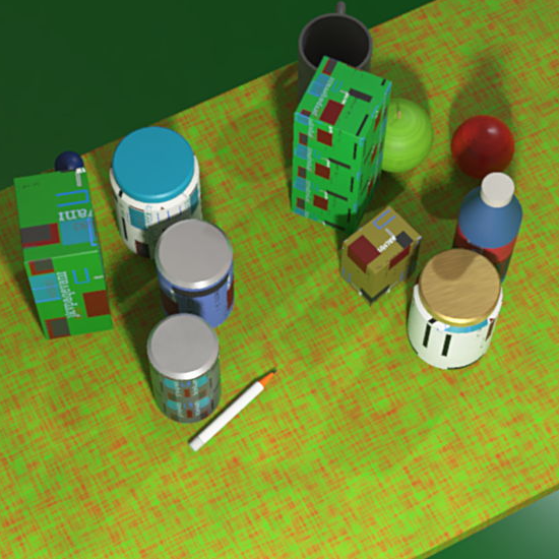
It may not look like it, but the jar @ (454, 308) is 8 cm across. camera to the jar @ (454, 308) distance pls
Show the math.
Real size: about 8.0 cm (given)
Endpoints: (413, 297), (495, 320)
Size in pixels = sqrt((495 - 413)^2 + (320 - 297)^2) = 85 px
Focal length: about 1730 px
Depth = focal length * real size / size in pixels = 1730 * 8.0 / 85 = 162.8 cm
